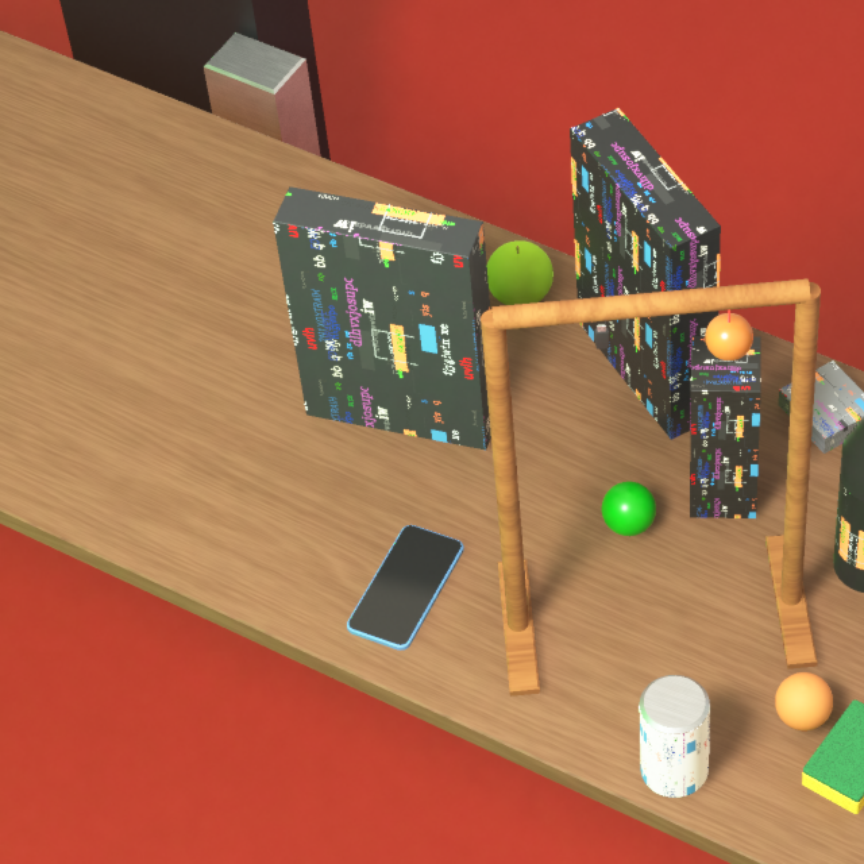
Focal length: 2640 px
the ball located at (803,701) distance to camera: 8.4 ft
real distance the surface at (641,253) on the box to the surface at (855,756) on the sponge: 1.8 ft
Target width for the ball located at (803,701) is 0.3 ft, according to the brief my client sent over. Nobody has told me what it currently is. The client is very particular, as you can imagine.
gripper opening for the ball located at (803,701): 0.2 ft
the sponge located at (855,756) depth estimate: 8.3 ft
